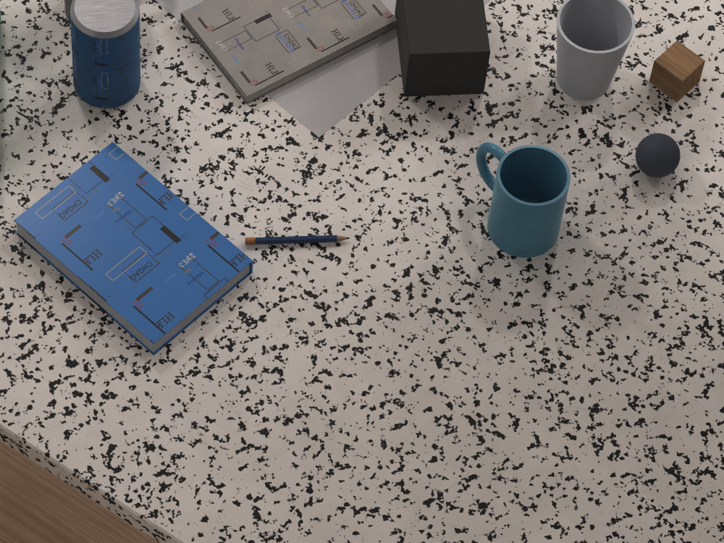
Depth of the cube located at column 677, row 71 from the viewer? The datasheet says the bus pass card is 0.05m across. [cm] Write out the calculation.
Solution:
Real size ≈ 4.5 cm
Endpoints: (658, 57), (695, 84)
Size in pixels = sqrt((695 - 658)^2 + (84 - 57)^2) = 46 px
Focal length ≈ 2780 px
Depth = focal length * real size / size in pixels = 2780 * 4.5 / 46 = 272.0 cm
